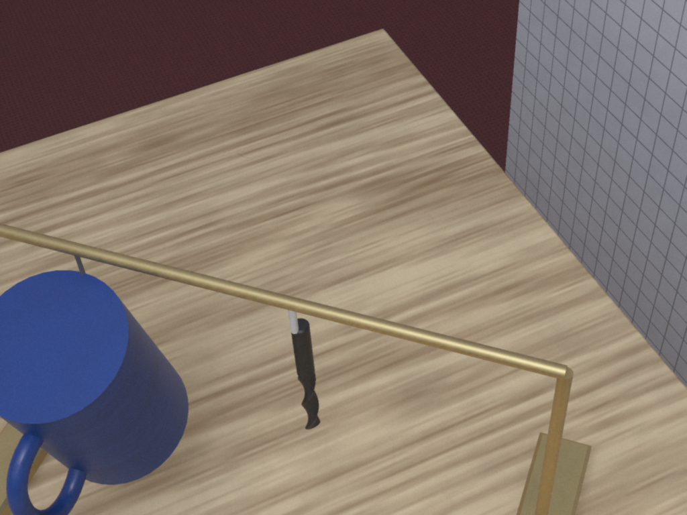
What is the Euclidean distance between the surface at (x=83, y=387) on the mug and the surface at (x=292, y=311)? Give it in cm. 10.3 cm
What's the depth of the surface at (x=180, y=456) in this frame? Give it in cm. 63.7 cm
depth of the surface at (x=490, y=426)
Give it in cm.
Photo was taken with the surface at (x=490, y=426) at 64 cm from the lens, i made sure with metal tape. 64 cm
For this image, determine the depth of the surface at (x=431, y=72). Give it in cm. 236.2 cm
